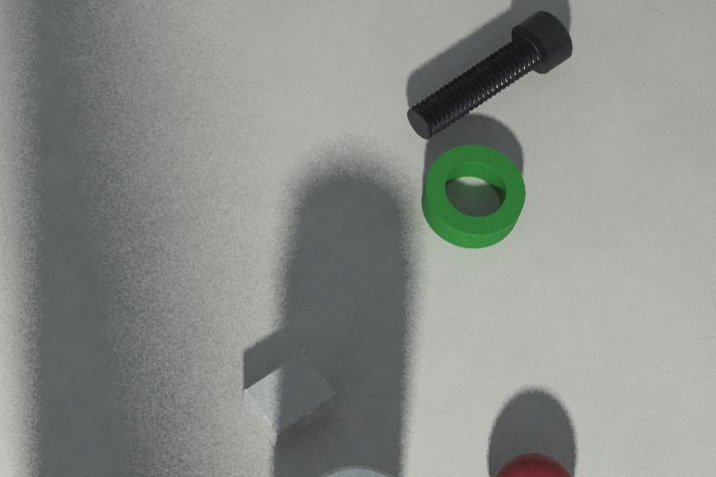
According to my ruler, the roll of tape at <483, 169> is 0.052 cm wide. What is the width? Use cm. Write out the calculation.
0.052 cm can't be right, so I'll go by the picture.
Depth ≈ 91.8 cm
Opposite edges: (425, 180), (520, 212)
Size in pixels = √((520 - 425)² + (212 - 180)²) = 100 px
Focal length ≈ 1750 px
Real size = depth · size in pixels / focal length = 91.8 · 100 / 1750 = 5.2 cm
